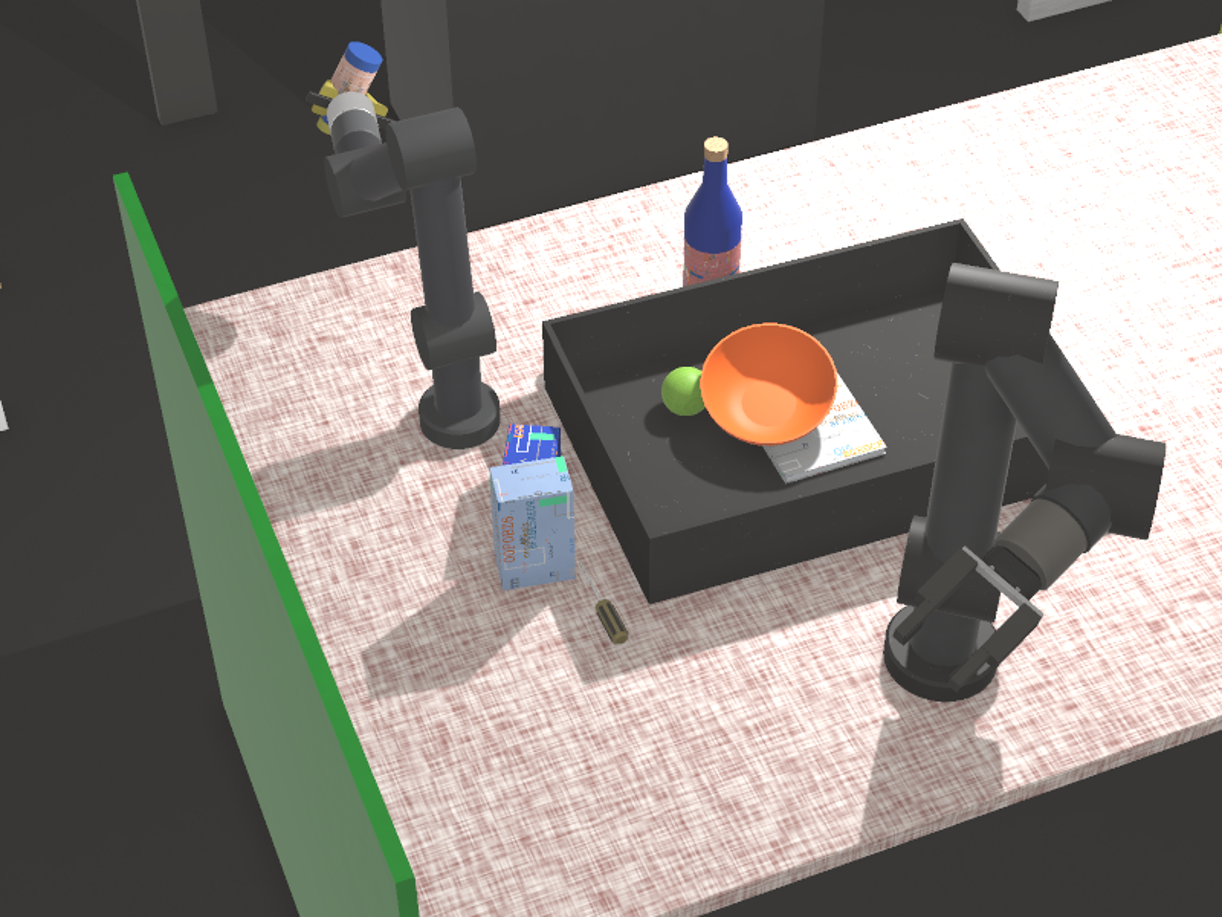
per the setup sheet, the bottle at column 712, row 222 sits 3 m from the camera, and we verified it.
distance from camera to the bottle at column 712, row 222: 3 m
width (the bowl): 0.18 m
